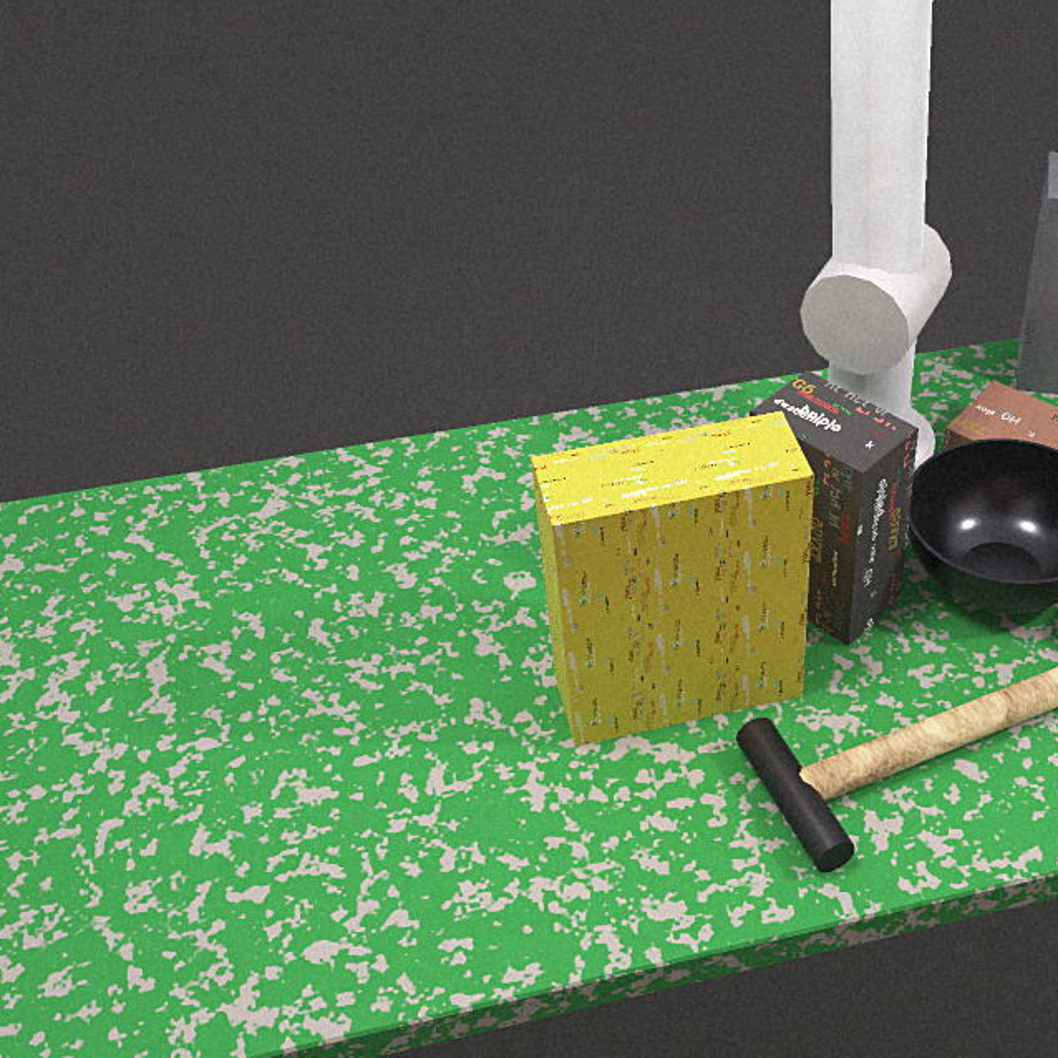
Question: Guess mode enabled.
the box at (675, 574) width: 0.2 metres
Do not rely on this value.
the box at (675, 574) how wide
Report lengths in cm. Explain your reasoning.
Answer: Depth ≈ 97.0 cm
Endpoints: (548, 602), (808, 554)
Apparent size = √((808 - 548)² + (602 - 554)²) = 264 px
Focal length ≈ 1600 px
Actual size = depth · apparent size / focal length = 97.0 · 264 / 1600 = 16.0 cm
